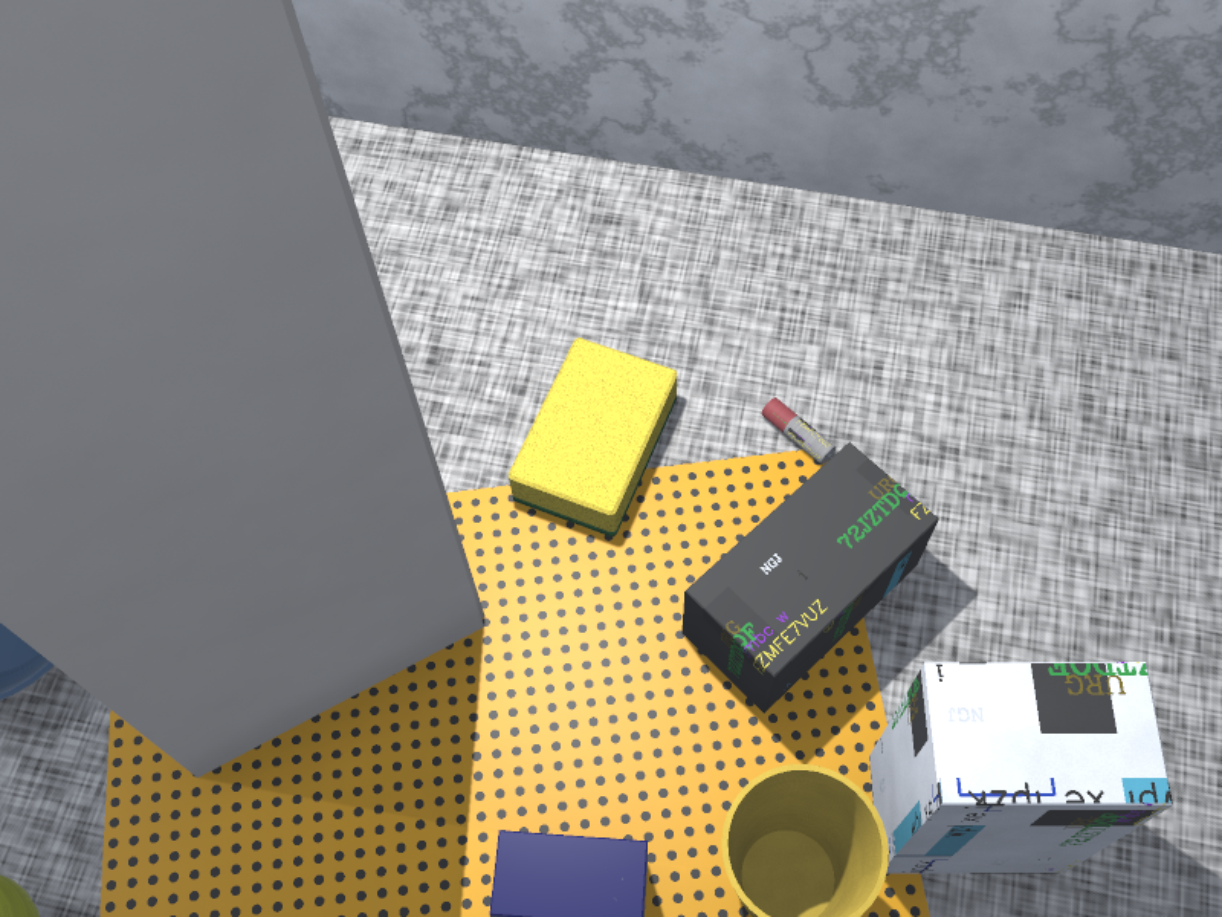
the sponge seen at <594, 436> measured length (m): 0.11
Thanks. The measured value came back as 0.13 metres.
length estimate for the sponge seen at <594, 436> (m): 0.13
